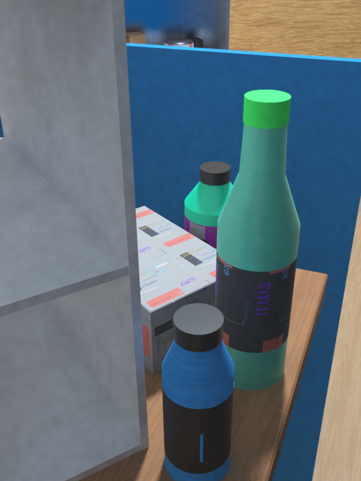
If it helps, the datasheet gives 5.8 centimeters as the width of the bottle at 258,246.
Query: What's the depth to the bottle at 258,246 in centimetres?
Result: 38 centimeters
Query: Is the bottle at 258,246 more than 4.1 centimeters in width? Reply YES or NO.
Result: YES
